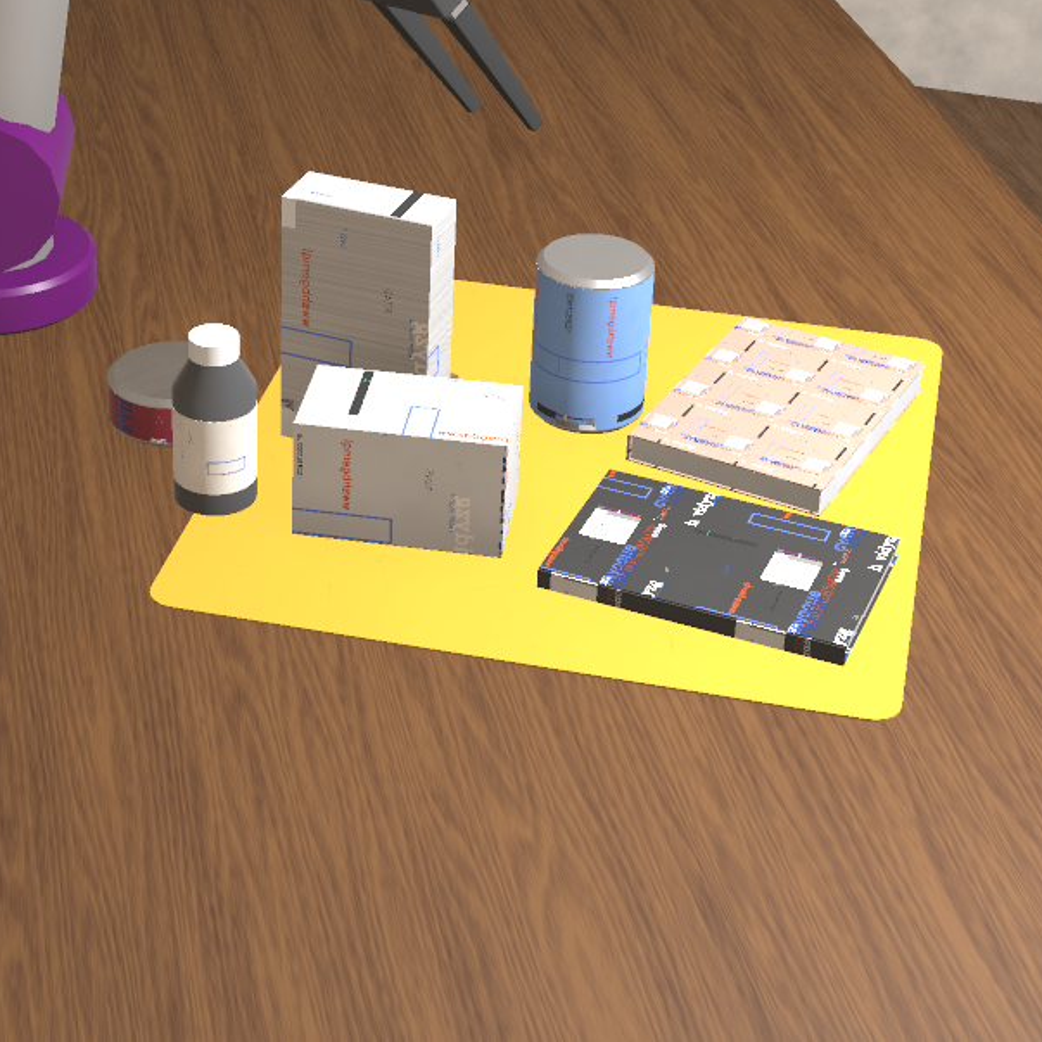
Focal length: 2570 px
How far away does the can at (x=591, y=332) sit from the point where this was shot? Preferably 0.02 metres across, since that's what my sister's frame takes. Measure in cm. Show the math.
True size ≈ 7.2 cm
Edges: (532, 330), (648, 336)
Size in the image = √((648 − 532)² + (336 − 330)²) = 116 px
Depth = focal length × true size / size in the image = 2570 × 7.2 / 116 = 159.5 cm
